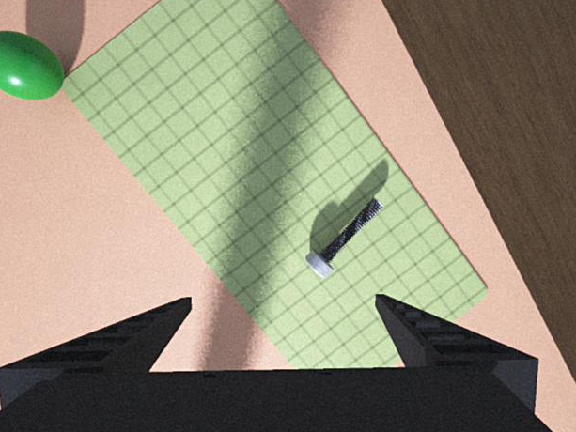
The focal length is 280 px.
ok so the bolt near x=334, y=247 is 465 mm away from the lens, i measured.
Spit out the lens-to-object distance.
465 mm
